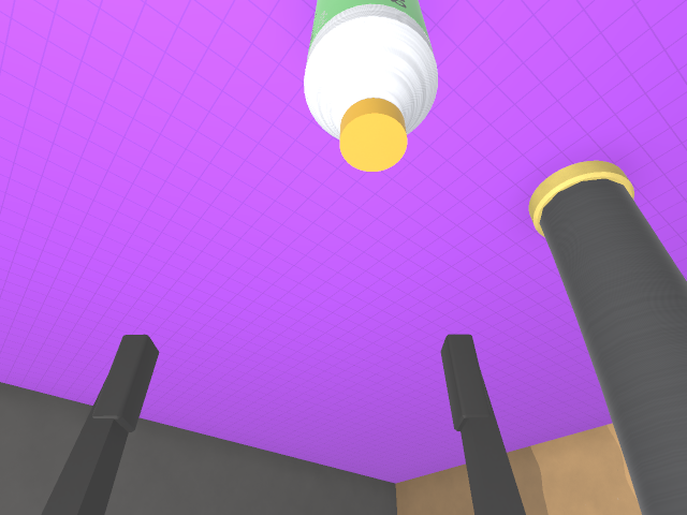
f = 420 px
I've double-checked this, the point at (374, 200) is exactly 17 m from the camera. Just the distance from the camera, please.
It looks closer to 17 inches, so I'd double-check that 17 m.
